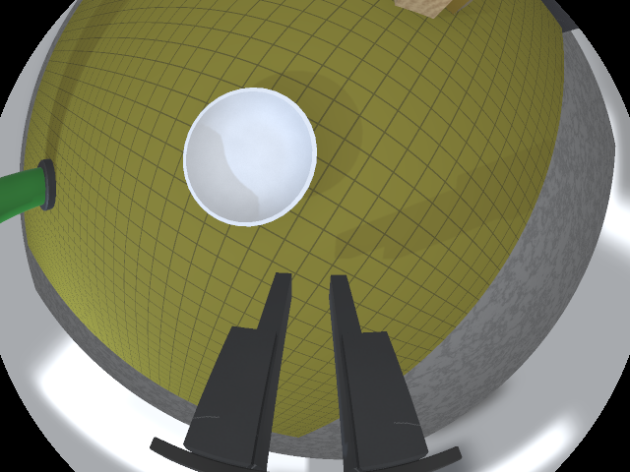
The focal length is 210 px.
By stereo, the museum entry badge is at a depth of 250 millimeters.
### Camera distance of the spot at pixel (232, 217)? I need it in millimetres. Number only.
144

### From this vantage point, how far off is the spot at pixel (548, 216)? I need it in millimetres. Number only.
991

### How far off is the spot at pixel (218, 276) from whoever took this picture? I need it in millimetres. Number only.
182

